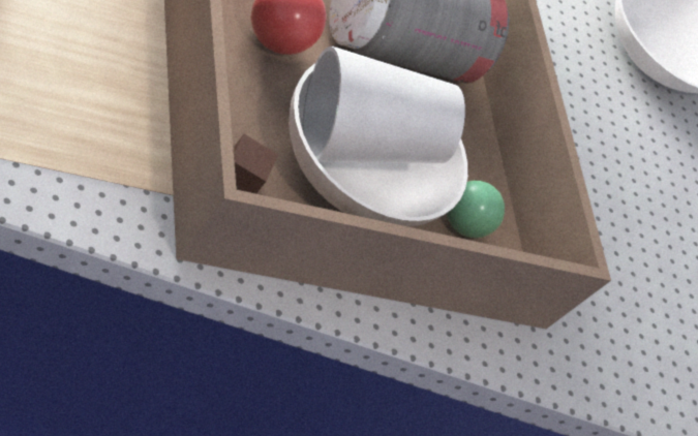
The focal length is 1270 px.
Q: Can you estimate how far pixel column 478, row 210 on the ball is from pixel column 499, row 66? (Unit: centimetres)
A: 18
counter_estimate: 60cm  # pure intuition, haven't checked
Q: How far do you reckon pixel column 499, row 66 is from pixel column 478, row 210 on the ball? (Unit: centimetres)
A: 18
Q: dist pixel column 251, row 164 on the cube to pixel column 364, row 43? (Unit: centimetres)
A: 17.6
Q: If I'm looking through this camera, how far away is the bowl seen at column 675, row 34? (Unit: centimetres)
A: 126.7
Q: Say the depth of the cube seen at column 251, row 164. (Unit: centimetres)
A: 85.5
